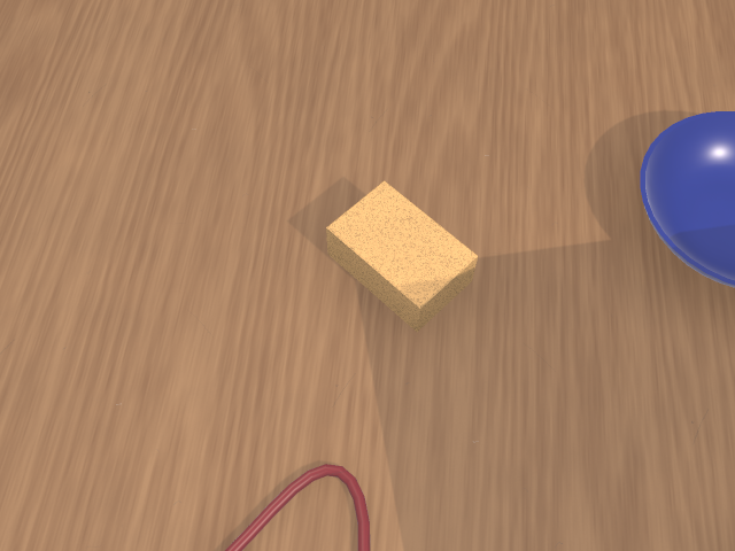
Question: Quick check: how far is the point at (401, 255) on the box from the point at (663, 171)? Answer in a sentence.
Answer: I'd say 17.8 centimeters.

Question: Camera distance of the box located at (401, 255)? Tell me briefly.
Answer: Maybe 45 centimeters.

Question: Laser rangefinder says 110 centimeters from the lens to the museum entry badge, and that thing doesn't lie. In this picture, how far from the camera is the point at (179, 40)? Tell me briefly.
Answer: Close to 57.2 centimeters.

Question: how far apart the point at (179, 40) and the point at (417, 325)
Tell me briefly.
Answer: About 27.8 centimeters apart.

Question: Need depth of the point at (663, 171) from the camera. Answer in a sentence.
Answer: The point at (663, 171) sits about 50 centimeters away.

